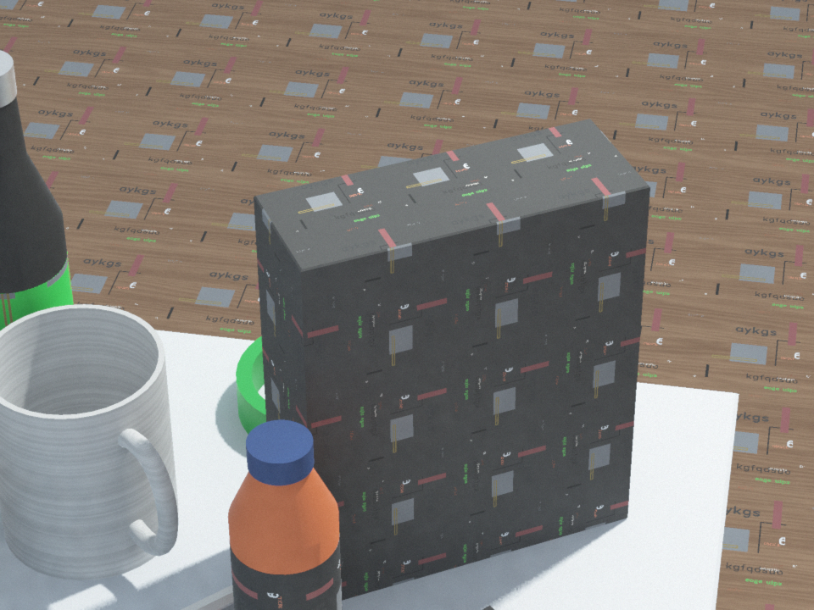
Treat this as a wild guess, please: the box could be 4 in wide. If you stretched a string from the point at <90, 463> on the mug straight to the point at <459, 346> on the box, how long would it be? 7.5 in
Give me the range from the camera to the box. 42.6 in
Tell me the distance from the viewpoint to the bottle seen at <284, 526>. 40.7 in
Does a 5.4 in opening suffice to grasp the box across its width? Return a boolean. False
